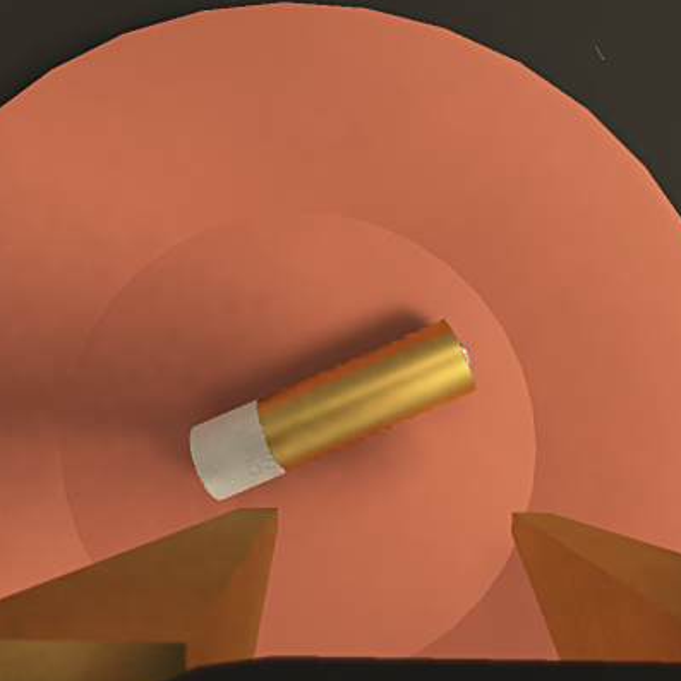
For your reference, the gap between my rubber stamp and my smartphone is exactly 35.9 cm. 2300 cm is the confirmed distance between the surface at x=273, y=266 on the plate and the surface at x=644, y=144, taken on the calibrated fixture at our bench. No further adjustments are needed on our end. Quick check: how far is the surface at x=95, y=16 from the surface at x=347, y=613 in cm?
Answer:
About 16.3 cm.
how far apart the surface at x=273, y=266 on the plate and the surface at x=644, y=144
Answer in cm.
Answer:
That 2300 cm doesn't fit this picture. I'd estimate 9.8 cm.
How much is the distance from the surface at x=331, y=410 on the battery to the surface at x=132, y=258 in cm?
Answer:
About 6.3 cm.
